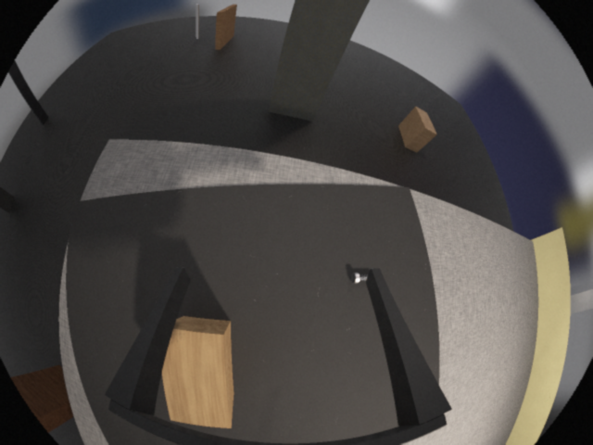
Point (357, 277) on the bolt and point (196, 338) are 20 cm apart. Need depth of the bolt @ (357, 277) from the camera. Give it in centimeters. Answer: The camera sees the bolt @ (357, 277) at a depth of 24.9 centimetres.
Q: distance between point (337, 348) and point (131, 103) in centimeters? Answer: In the real scene, point (337, 348) and point (131, 103) are separated by 293.6 centimetres, point to point.
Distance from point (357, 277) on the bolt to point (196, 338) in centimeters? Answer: The direct distance between point (357, 277) on the bolt and point (196, 338) works out to 20 centimetres.
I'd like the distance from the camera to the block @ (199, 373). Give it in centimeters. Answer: The camera is separated from the block @ (199, 373) by 12.2 centimetres.
